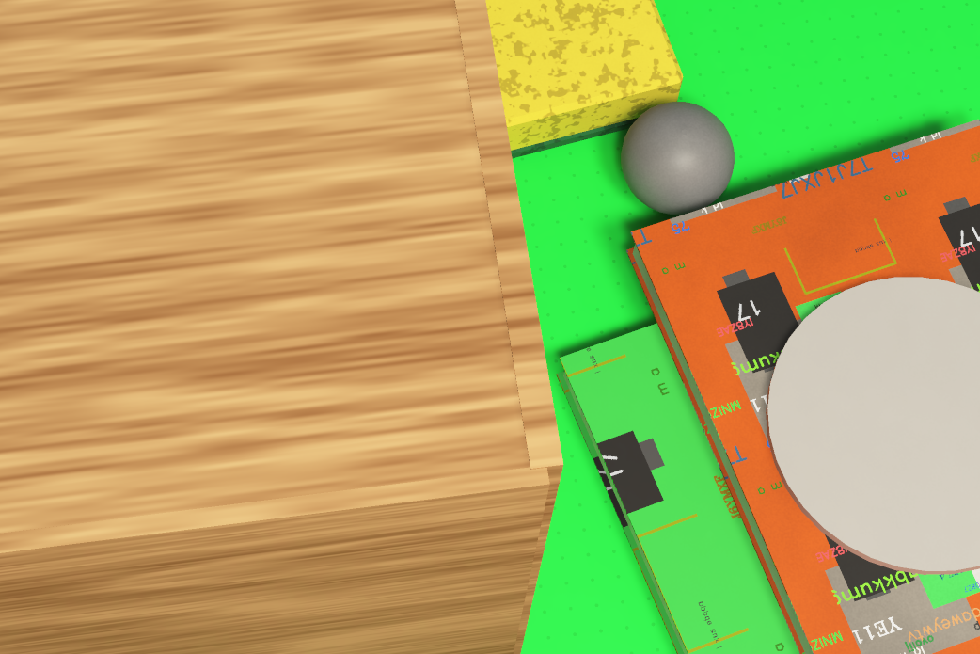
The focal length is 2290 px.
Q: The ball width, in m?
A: 0.039
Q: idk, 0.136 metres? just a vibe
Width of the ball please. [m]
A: 0.039
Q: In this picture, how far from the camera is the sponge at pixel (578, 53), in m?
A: 0.807
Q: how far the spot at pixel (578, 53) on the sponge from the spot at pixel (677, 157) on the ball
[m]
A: 0.056
